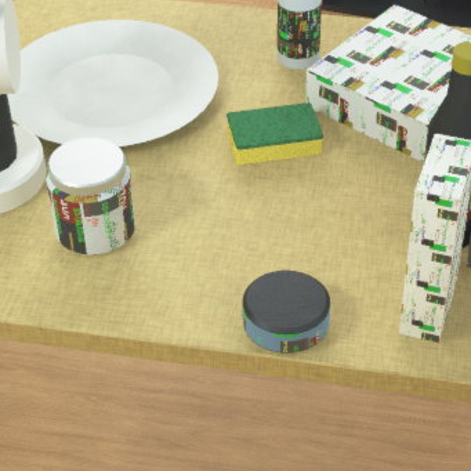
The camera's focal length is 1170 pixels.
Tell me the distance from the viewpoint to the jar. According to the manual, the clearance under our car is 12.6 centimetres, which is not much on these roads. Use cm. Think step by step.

Physical span ~ 11.9 cm
Endpoints: (84, 138), (96, 253)
Span in the image = sqrt((96 - 84)**2 + (253 - 138)**2) = 116 px
Distance = focal length * physical span / span in the image = 1170 * 11.9 / 116 = 120.0 cm
